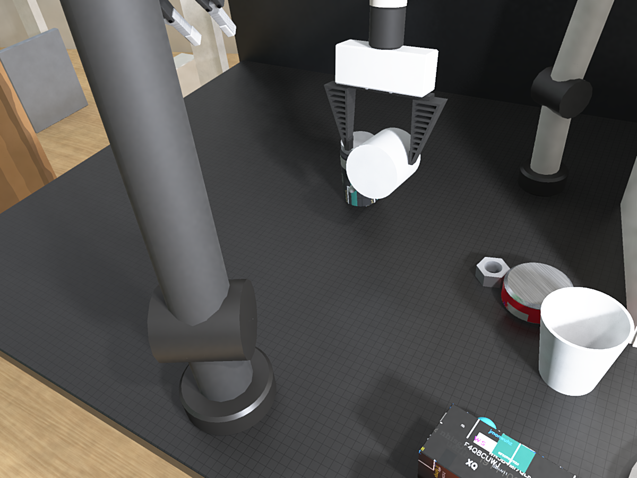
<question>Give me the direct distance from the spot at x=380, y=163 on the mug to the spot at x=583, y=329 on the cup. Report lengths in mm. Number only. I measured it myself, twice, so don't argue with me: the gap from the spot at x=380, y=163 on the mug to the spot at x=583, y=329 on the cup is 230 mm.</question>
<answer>230</answer>
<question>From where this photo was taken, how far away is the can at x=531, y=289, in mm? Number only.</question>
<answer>501</answer>
